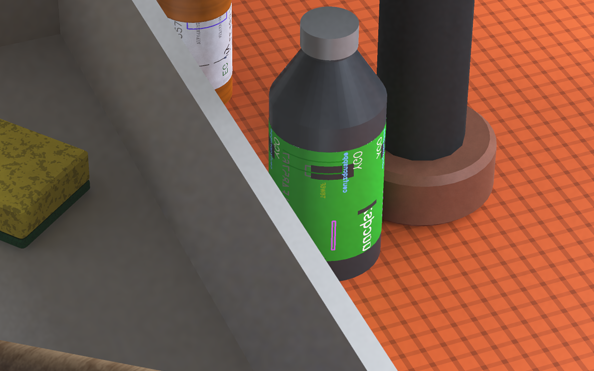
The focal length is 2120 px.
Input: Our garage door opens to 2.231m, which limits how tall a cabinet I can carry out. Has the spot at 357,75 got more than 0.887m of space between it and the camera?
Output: Yes
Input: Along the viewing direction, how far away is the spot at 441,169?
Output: It's 1.165m away.
